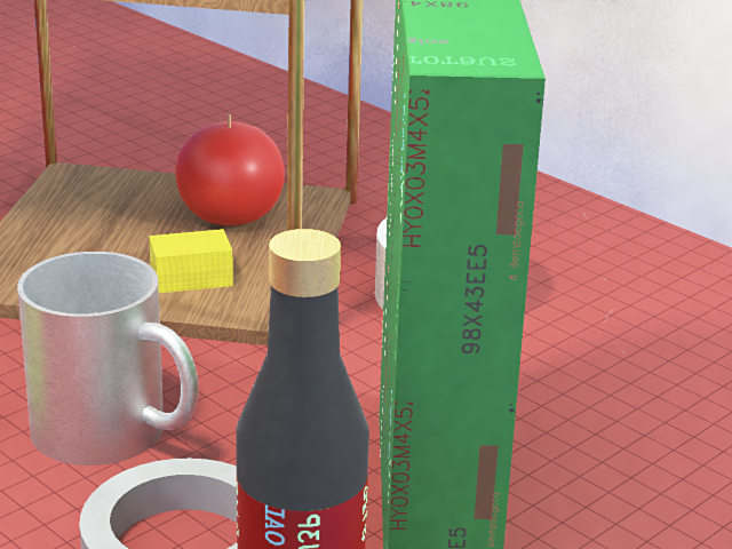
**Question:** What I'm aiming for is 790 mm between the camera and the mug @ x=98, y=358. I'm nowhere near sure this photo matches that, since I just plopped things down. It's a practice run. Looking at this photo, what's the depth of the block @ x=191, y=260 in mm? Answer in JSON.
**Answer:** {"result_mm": 1060}

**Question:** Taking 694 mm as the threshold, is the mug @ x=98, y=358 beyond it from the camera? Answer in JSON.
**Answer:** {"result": true}

